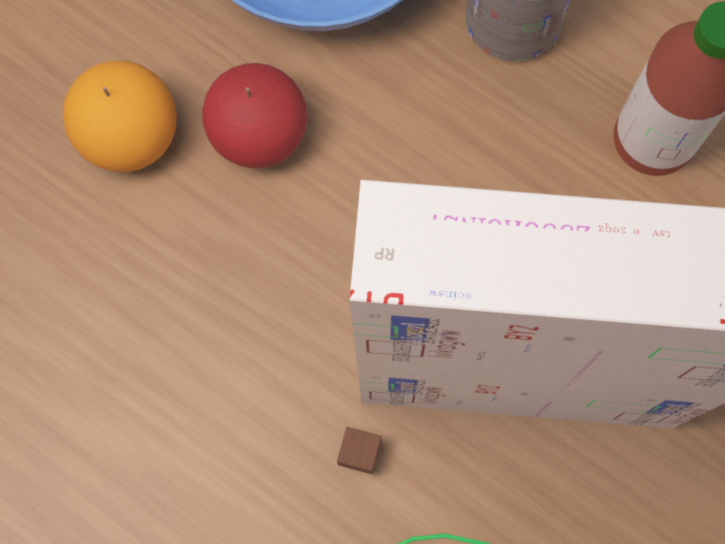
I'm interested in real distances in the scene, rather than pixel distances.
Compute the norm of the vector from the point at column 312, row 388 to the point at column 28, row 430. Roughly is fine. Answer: Around 19 cm
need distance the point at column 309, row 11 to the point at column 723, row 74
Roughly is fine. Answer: Around 31 cm
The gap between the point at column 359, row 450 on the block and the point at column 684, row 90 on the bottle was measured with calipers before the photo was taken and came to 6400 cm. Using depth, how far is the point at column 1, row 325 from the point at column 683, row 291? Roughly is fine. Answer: Around 49 cm
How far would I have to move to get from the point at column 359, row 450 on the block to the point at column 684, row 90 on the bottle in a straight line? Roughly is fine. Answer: It looks closer to 30 cm, so I'd double-check that 6400 cm.
